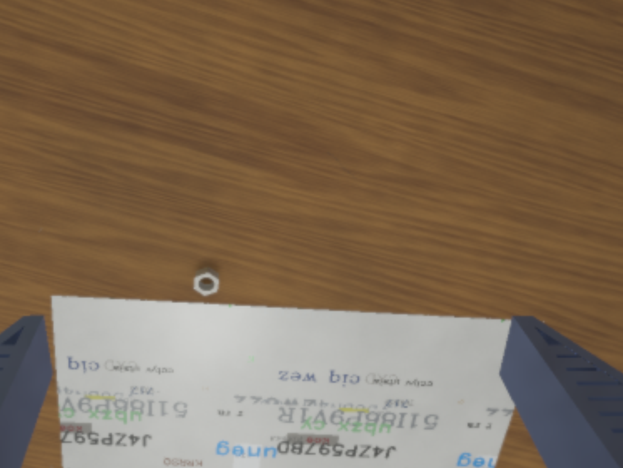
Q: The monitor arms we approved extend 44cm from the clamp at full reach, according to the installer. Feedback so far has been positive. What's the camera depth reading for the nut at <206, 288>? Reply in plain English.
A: 26.8cm.
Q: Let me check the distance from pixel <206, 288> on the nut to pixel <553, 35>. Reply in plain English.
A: approx 15.9cm
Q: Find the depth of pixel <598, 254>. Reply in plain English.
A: I'd estimate 28.4cm.
